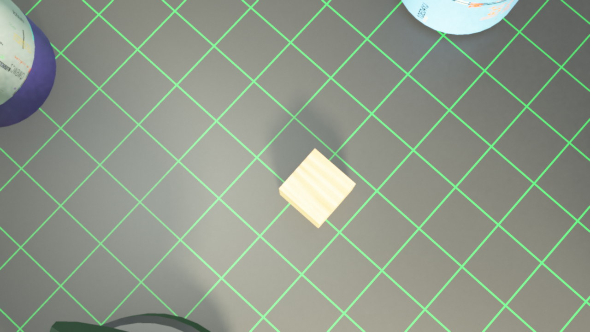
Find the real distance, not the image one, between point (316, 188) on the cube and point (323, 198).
approx 0.7 centimetres
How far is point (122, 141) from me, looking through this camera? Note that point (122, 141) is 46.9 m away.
46.9 m can't be right. It looks like about 46.9 centimetres.
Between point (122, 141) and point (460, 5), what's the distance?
Somewhere around 22.3 centimetres.
